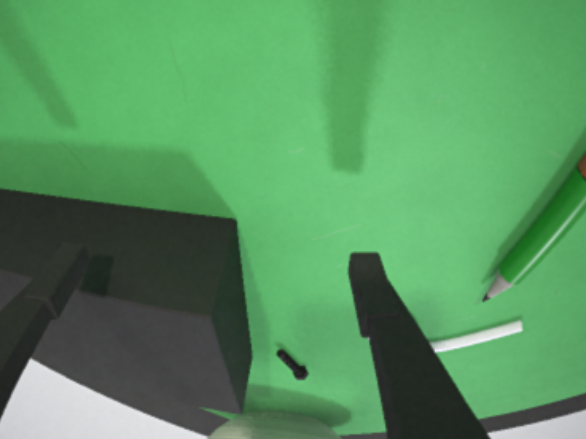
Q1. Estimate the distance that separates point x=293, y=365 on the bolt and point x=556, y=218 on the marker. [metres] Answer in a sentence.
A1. The Euclidean distance from point x=293, y=365 on the bolt to point x=556, y=218 on the marker measures 0.187 m.

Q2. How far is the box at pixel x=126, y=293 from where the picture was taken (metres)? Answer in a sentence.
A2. The camera sees the box at pixel x=126, y=293 at a depth of 0.127 m.

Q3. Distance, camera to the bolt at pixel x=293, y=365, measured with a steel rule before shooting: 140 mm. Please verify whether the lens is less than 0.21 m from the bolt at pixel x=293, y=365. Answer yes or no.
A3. yes

